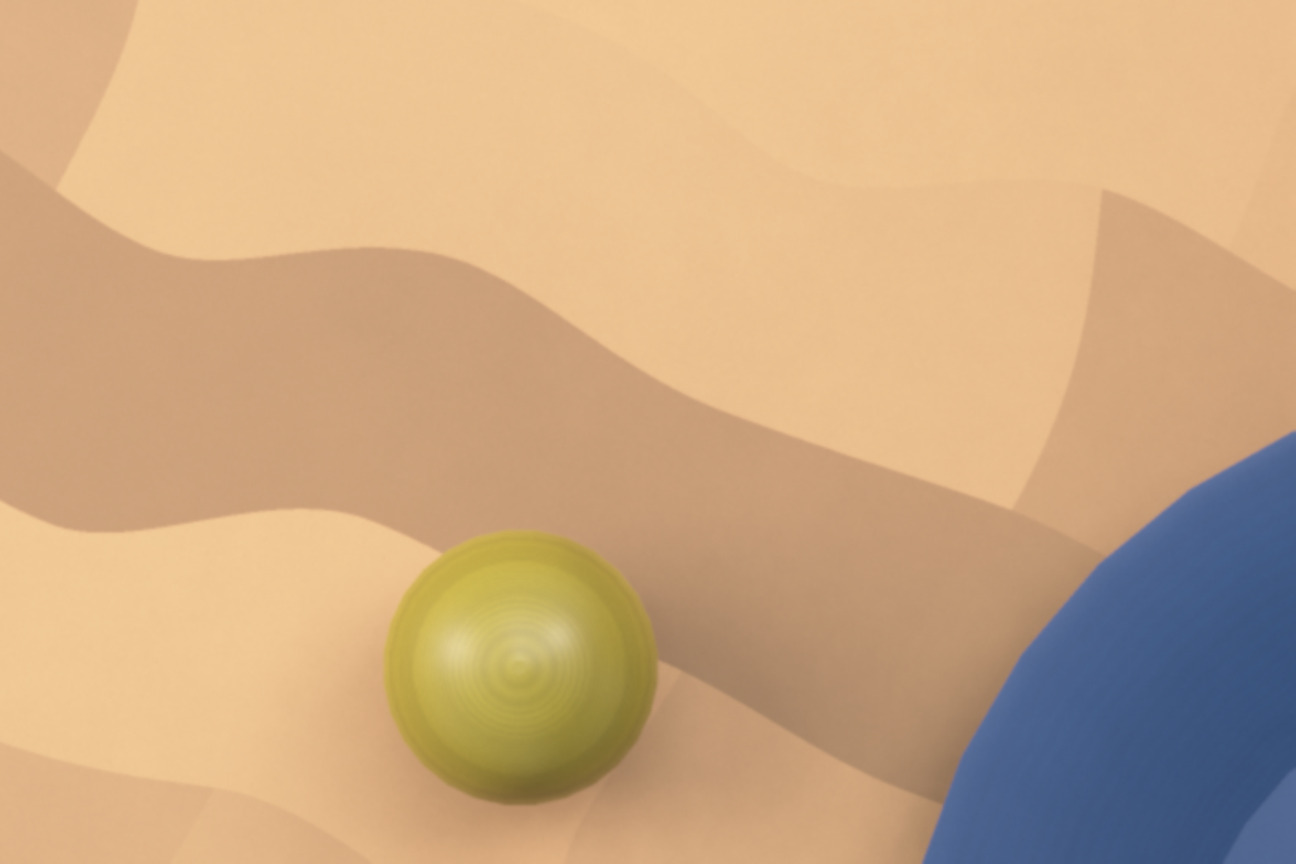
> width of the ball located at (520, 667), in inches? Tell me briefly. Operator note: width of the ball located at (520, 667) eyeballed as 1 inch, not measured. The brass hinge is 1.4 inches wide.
The span of the ball located at (520, 667) from edge to edge is 1.4 inches.
